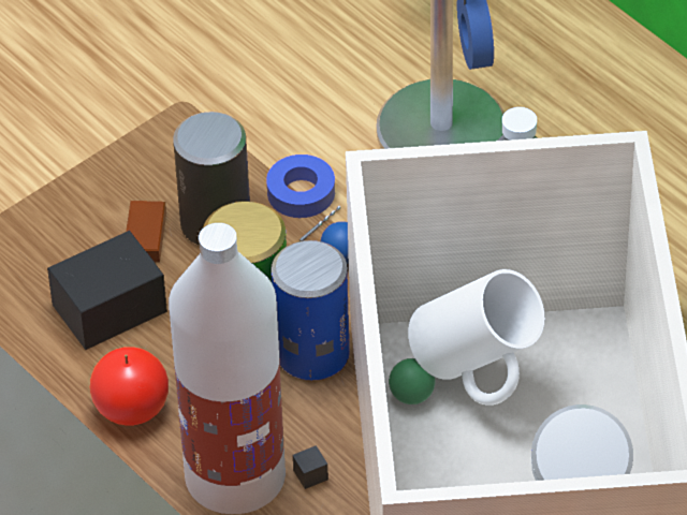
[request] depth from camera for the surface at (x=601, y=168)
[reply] 2.86 metres.
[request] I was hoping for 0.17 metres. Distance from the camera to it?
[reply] 2.86 metres.
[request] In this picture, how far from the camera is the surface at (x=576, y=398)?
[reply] 2.93 metres.
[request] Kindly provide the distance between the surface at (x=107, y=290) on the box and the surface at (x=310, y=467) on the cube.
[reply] 0.26 metres.
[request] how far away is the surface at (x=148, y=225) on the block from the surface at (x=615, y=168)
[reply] 0.46 metres.
